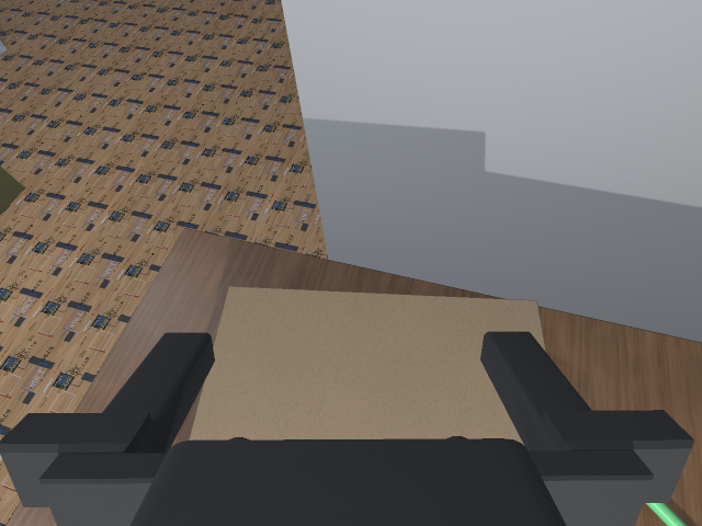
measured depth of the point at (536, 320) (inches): 11.2
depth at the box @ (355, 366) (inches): 10.7
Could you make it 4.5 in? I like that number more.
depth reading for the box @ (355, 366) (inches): 10.7
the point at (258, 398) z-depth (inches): 10.4
